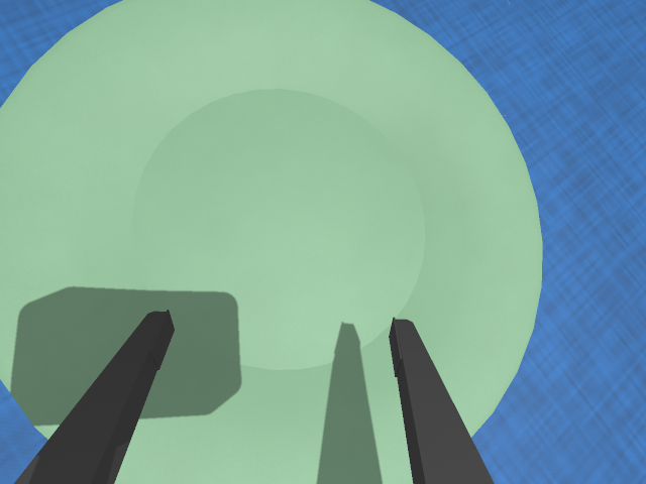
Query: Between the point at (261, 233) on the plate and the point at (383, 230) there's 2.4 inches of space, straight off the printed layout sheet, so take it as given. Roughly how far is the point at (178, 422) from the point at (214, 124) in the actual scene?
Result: 5.3 inches
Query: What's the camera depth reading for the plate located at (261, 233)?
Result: 7.4 inches
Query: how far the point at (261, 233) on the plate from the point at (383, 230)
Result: 2.4 inches
